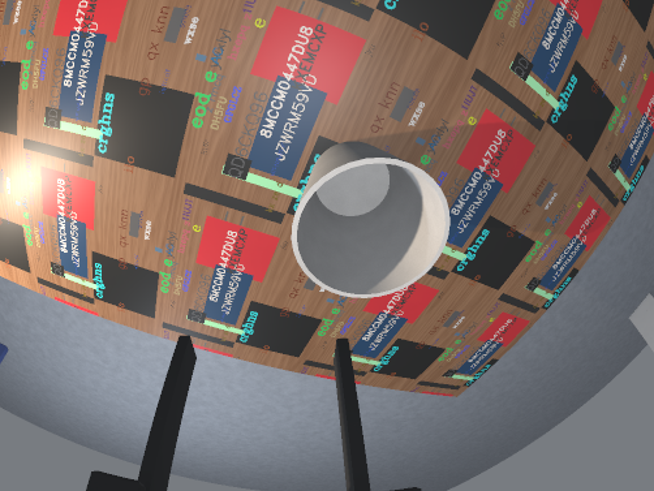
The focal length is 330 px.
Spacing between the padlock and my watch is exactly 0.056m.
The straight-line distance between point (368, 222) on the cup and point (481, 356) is 0.284m.
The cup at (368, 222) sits 0.252m from the camera.
